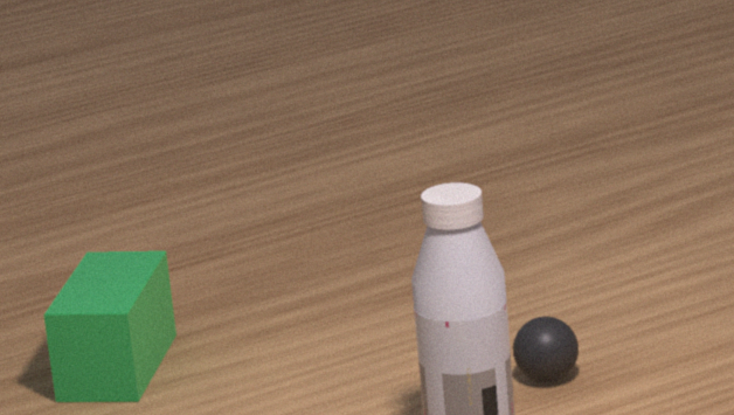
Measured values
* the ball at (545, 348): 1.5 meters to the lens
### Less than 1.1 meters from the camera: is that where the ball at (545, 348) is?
No.

